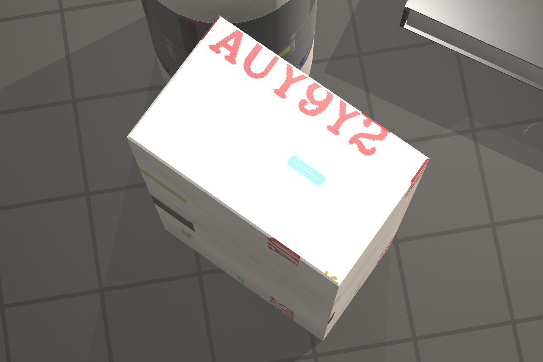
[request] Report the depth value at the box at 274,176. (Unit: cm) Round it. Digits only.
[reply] 49
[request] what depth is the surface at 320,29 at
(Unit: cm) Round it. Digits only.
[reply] 68
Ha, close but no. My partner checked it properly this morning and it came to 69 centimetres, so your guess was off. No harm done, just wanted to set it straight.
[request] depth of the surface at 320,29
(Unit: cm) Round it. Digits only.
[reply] 69
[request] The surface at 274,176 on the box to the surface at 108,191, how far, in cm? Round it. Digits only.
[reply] 20
